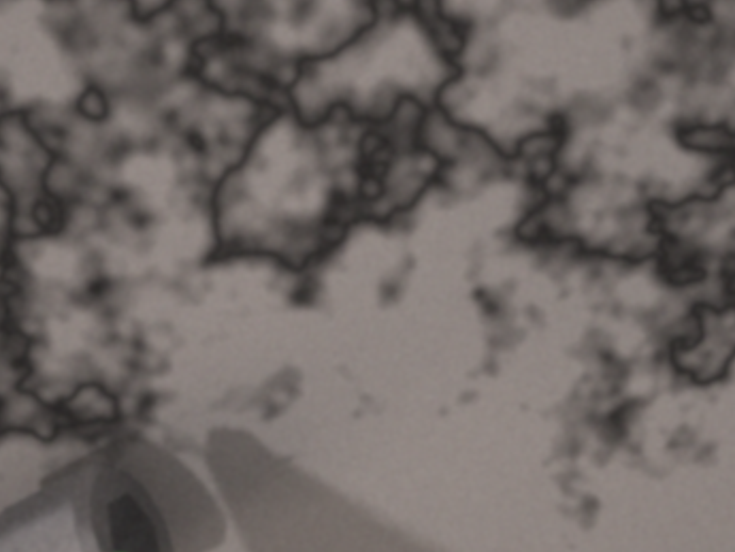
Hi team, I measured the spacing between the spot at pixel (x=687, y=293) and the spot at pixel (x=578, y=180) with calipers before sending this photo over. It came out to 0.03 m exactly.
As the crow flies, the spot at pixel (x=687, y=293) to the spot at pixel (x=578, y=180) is 0.03 m.
